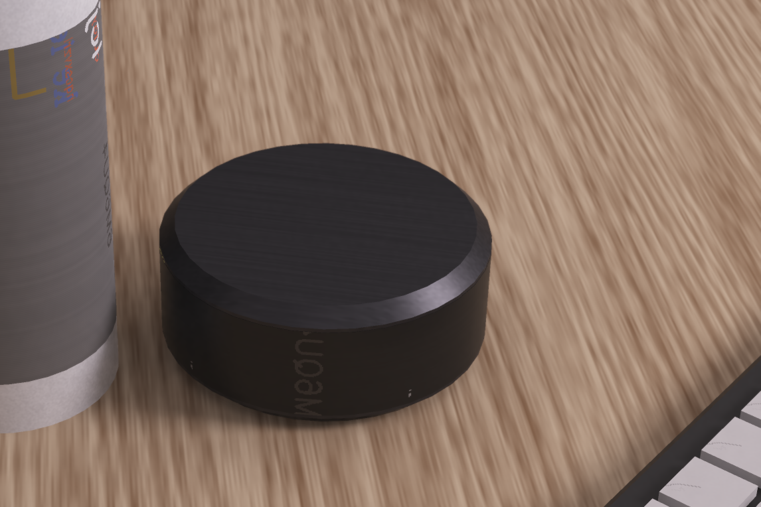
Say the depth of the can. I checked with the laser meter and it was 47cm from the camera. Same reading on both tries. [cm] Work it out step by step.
Depth: about 47.0 cm (your figure)
Answer: 47.0 cm
